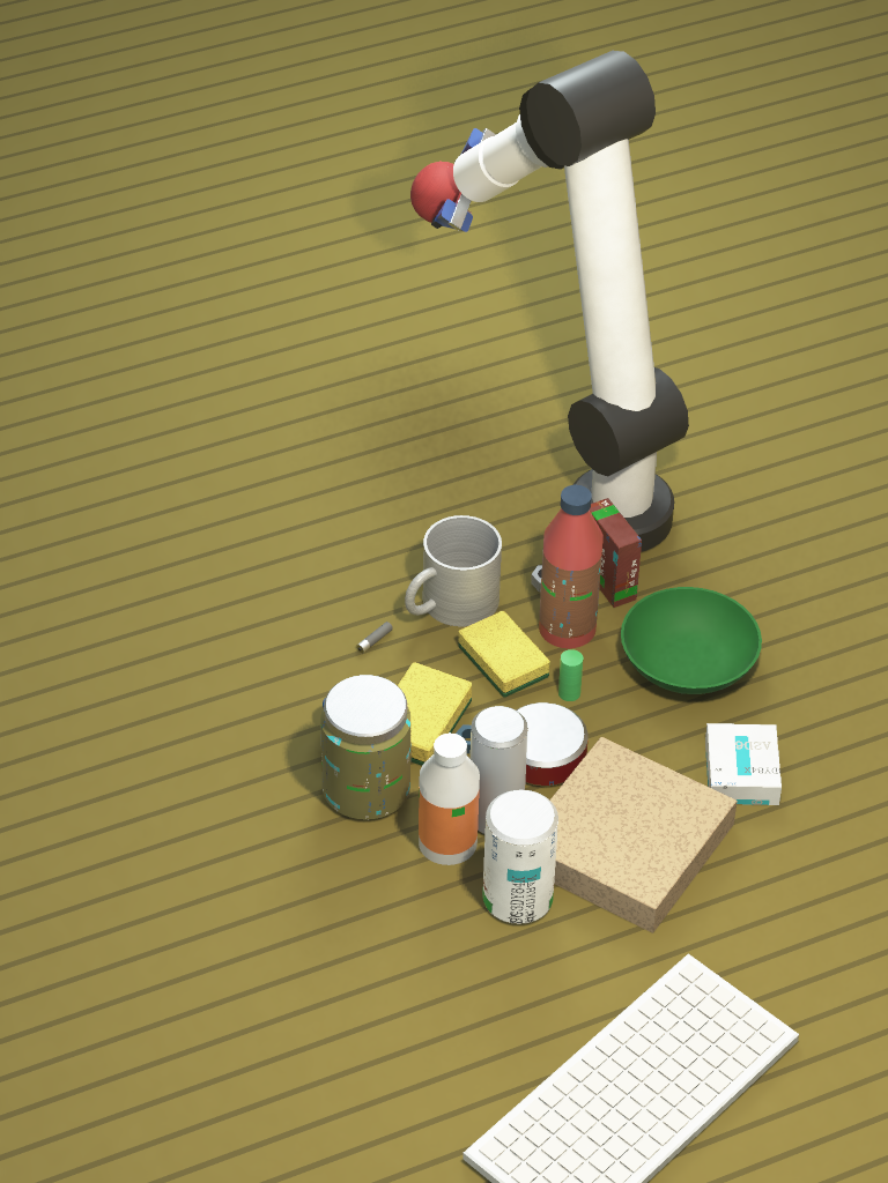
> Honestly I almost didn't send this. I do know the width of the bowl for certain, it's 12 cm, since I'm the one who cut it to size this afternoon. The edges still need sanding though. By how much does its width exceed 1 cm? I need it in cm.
11 cm
